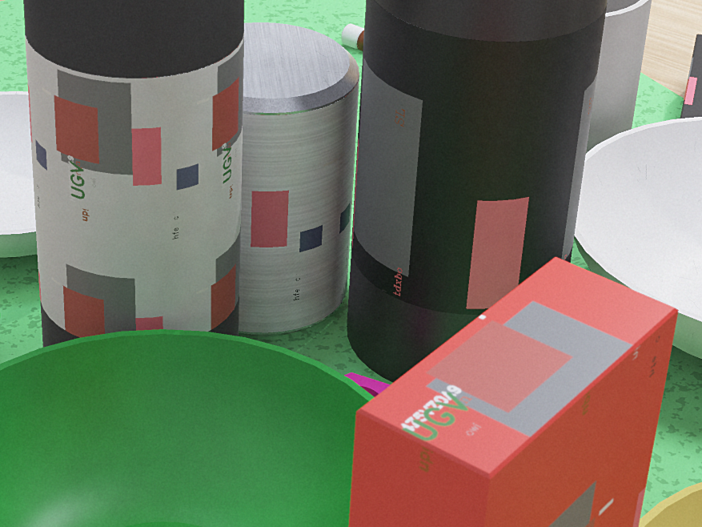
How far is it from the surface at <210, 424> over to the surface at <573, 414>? 23.5 cm
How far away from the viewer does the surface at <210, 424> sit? 63.4 cm
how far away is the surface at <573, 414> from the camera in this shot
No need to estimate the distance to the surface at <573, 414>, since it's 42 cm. 42 cm
